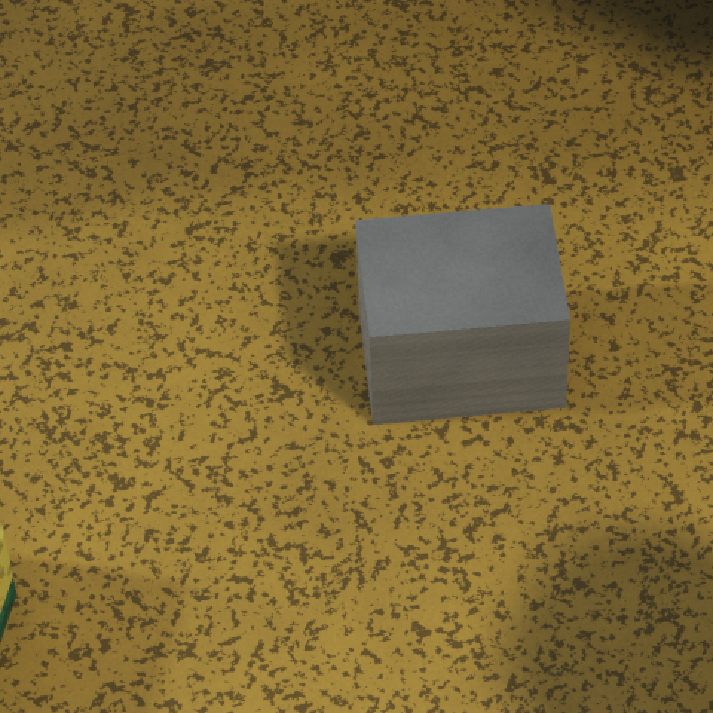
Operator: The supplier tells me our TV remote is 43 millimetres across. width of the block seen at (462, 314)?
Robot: It's about 46 millimetres across.
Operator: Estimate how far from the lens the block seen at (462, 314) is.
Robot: 659 millimetres, roughly.
